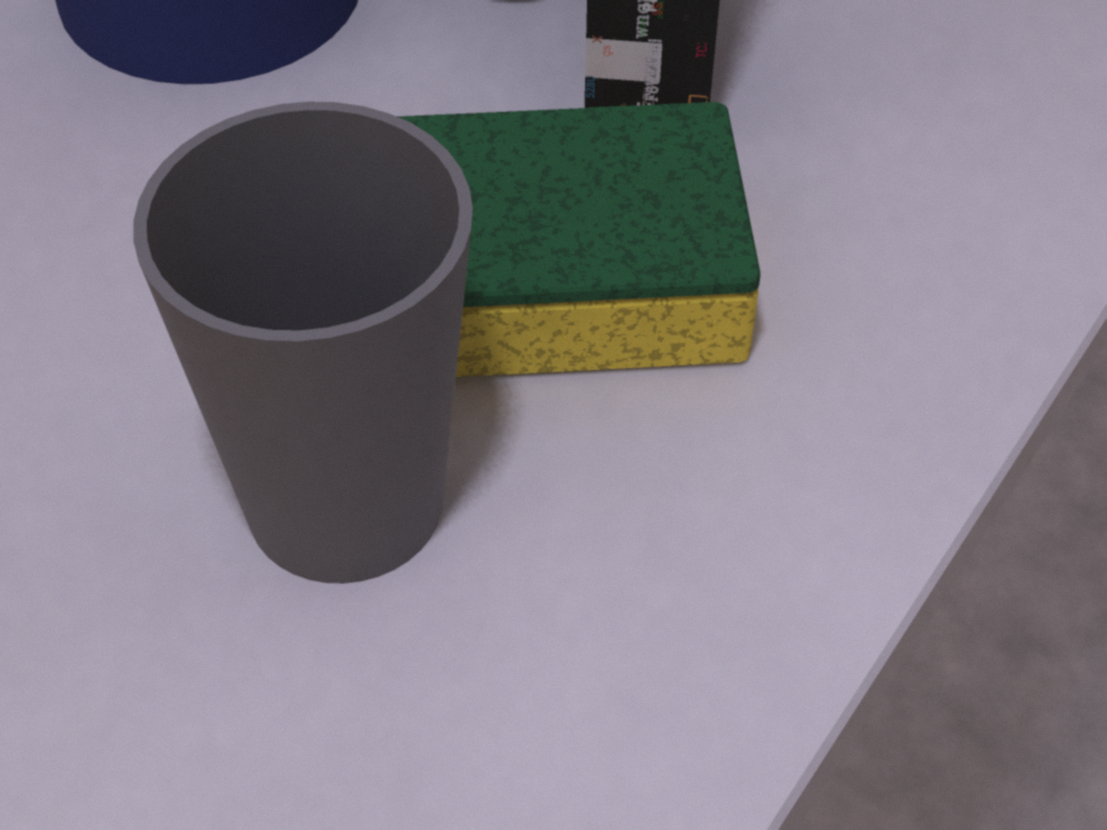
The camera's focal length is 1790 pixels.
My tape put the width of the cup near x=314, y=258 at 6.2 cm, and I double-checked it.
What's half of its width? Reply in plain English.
It works out to 3.1 cm.

